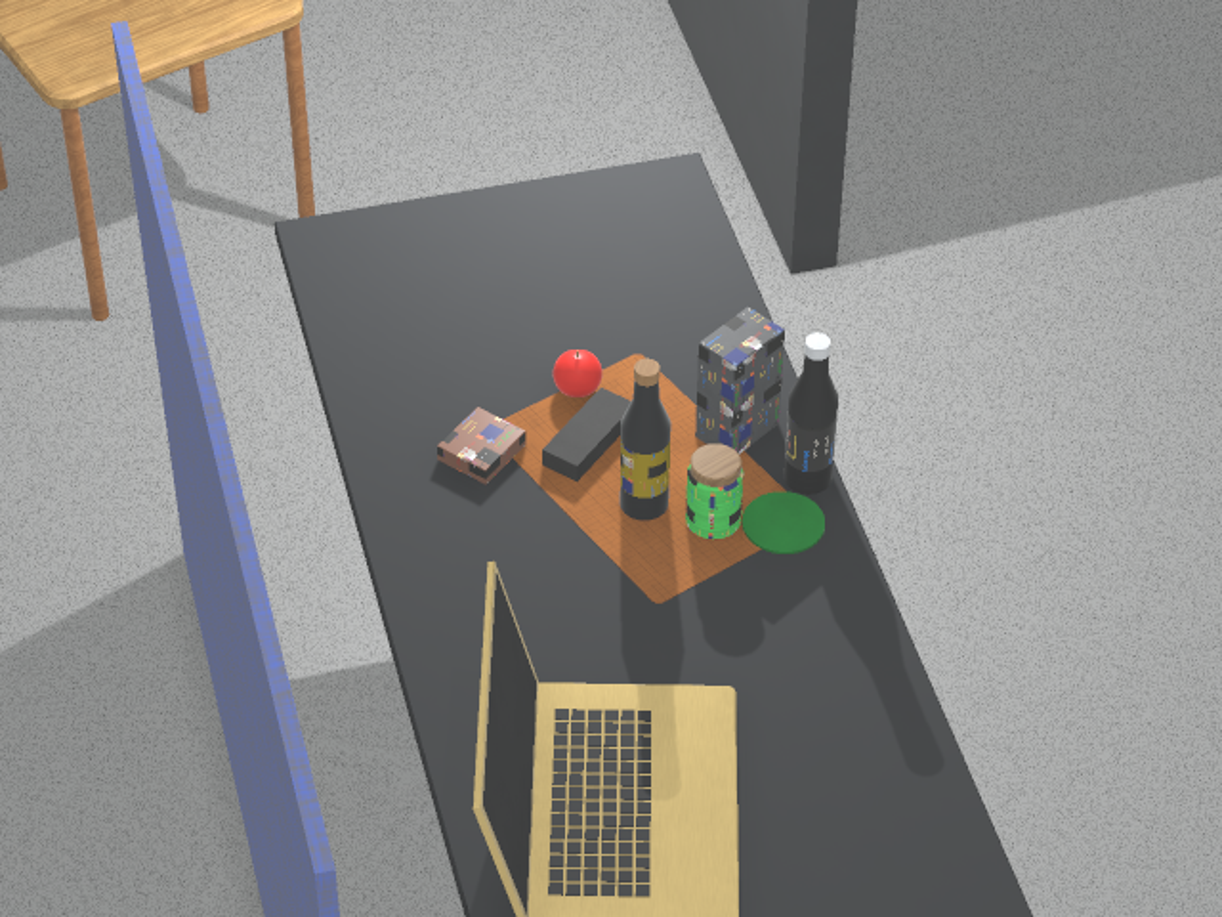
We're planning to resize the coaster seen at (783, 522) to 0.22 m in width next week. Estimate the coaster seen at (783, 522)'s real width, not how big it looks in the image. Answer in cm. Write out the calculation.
Depth ~ 374.4 cm
Edge pixels: (743, 522), (823, 522)
Apparent span = 823 - 743 = 80 px
Focal length ~ 3060 px
Real span = depth * apparent span / focal length = 374.4 * 80 / 3060 = 9.8 cm
